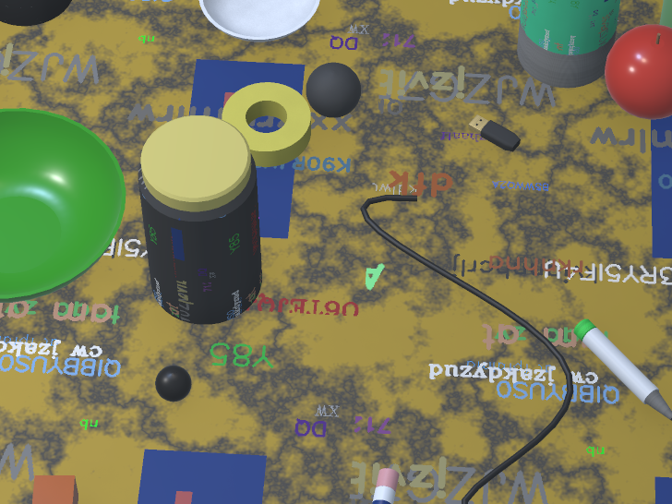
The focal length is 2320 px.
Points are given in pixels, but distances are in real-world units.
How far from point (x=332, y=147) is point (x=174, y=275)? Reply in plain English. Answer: Going straight from point (x=174, y=275) to point (x=332, y=147) covers 0.7 feet.
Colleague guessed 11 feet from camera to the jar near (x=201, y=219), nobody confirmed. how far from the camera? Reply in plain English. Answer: The jar near (x=201, y=219) is at a depth of 5.2 feet.
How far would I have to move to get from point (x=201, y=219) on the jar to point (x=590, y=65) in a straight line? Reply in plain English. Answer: Going straight from point (x=201, y=219) on the jar to point (x=590, y=65) covers 1.3 feet.
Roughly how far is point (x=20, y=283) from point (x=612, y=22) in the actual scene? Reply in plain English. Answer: The distance from point (x=20, y=283) to point (x=612, y=22) is 1.6 feet.
